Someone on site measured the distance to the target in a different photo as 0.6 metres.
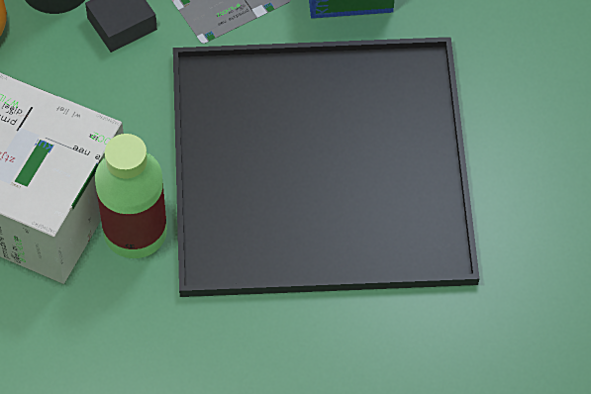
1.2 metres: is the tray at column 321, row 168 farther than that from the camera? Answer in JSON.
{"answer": true}

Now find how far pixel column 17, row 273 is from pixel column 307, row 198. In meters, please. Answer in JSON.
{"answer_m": 0.2}

